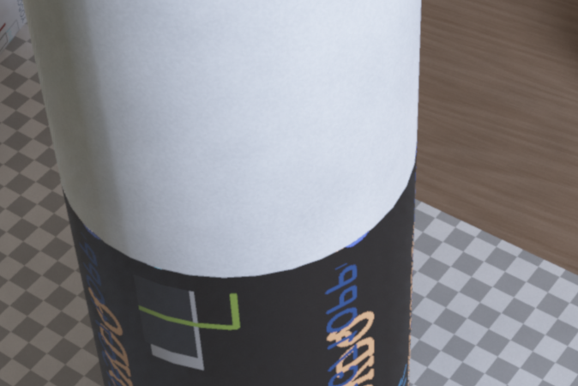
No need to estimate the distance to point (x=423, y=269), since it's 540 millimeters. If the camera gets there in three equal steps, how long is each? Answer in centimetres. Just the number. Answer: 18
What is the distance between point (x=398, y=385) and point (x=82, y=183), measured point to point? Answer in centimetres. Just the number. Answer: 11.7
